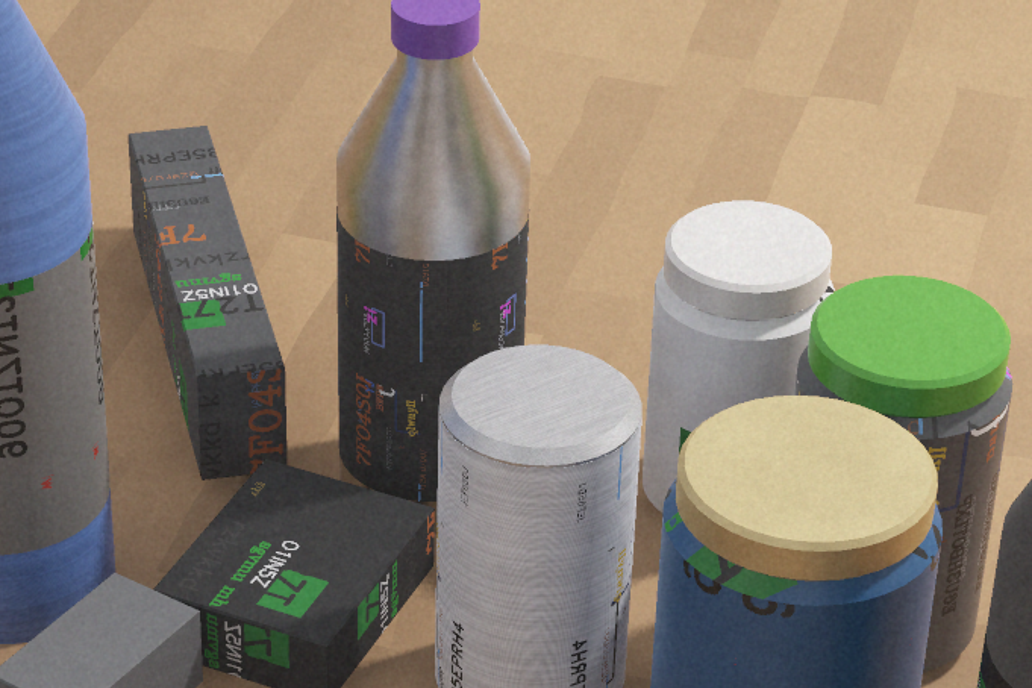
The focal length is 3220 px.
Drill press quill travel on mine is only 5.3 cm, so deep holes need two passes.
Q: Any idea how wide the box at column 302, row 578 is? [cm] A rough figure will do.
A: roughly 7 cm
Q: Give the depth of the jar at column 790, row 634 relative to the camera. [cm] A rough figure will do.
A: That's 98 cm.
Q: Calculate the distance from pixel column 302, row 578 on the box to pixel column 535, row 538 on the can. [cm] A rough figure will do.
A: Straight line: 11 cm.
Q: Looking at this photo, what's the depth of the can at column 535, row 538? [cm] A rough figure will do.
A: The can at column 535, row 538 sits about 104 cm away.
